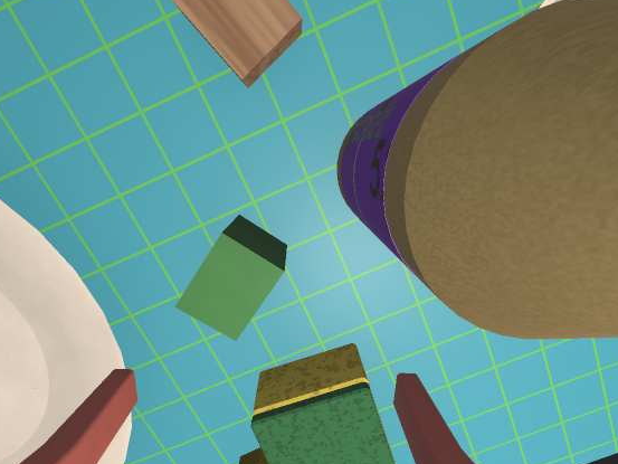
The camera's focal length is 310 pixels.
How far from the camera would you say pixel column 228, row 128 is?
Approximately 15 cm
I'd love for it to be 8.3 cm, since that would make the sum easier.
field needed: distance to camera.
Approximately 15 cm
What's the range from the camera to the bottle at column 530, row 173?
Approximately 4.2 cm
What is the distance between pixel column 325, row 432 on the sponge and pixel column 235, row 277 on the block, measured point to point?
Approximately 8.8 cm
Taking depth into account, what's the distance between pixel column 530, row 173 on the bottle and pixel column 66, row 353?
Approximately 21.2 cm
